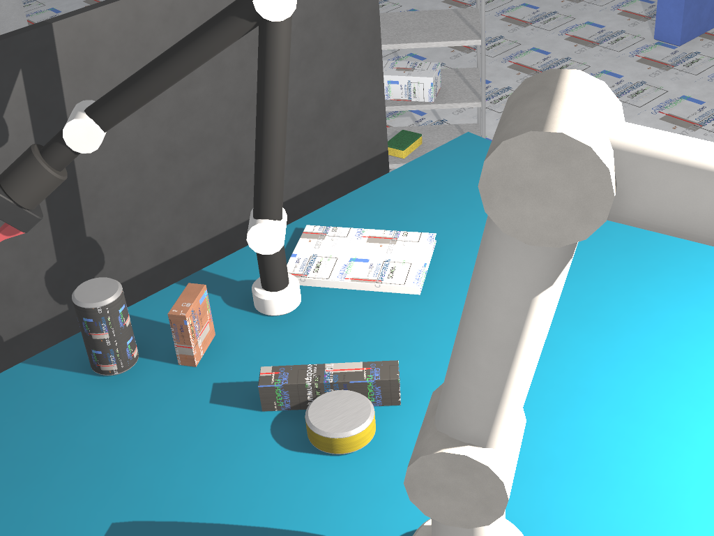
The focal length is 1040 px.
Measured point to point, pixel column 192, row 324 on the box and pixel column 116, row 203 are 0.44 metres apart.
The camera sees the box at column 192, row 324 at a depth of 1.39 metres.
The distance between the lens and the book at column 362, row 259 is 1.58 metres.
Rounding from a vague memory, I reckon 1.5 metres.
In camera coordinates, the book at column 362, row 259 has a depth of 1.58 metres.
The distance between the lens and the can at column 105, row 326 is 1.36 metres.
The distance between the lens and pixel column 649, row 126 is 3.28 metres.
